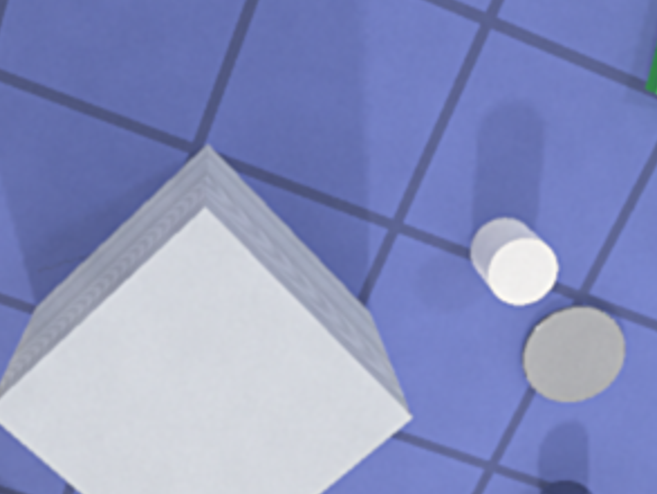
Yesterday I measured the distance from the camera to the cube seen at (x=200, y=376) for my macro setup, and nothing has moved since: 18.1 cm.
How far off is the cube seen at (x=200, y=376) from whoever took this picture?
18.1 cm.
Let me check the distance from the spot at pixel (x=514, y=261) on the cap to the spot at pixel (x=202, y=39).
8.2 cm.
